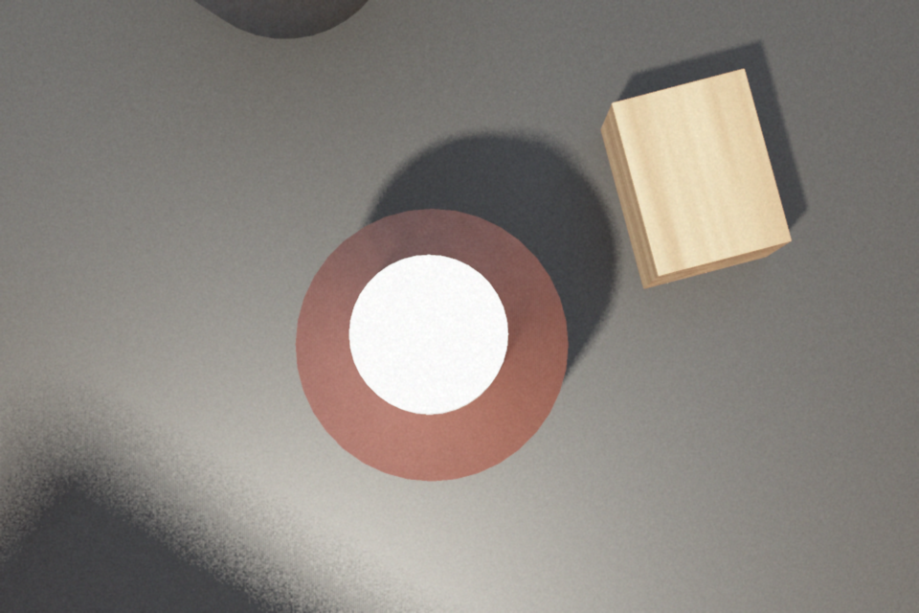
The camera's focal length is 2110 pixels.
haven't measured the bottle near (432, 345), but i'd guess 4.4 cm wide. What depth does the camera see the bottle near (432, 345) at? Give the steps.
Physical size ≈ 5.6 cm
Opposite edges: (335, 249), (527, 440)
Apparent size = √((527 - 335)² + (440 - 249)²) = 271 px
Distance from the camera = focal length · physical size / apparent size = 2110 · 5.6 / 271 = 43.6 cm
